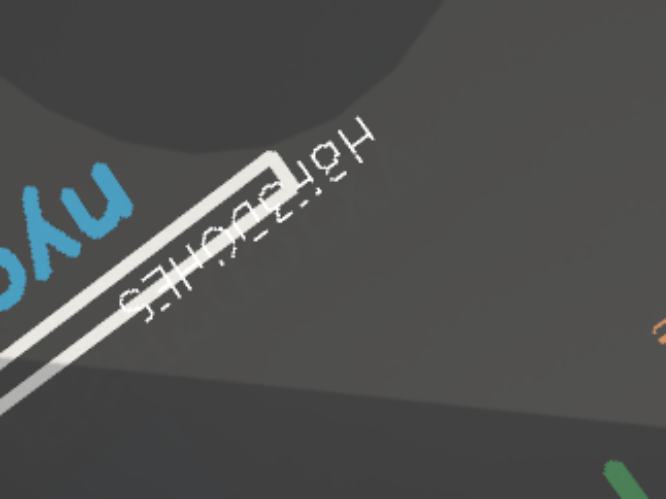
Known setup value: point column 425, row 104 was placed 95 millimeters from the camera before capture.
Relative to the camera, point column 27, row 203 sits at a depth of 102 millimeters.
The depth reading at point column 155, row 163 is 99 millimeters.
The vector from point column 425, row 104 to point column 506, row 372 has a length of 21 millimeters.
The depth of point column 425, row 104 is 95 millimeters.
